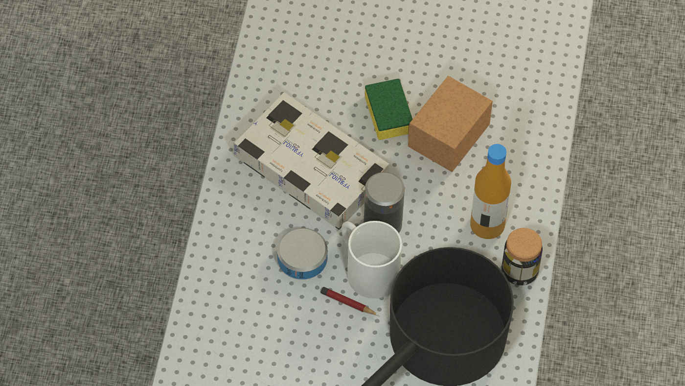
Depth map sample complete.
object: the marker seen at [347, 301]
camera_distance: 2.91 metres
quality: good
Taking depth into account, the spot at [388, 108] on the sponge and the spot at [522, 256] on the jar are 0.31 metres apart.
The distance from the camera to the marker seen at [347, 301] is 2.91 metres.
